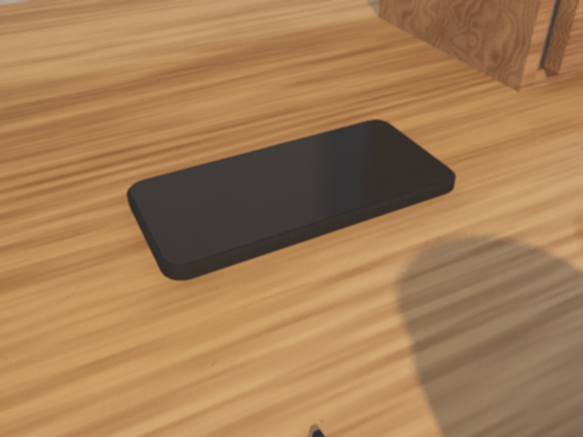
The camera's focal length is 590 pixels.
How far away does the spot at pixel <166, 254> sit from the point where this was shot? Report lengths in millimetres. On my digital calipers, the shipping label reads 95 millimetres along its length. About 231 millimetres
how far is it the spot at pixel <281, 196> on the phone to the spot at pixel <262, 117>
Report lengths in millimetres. About 91 millimetres
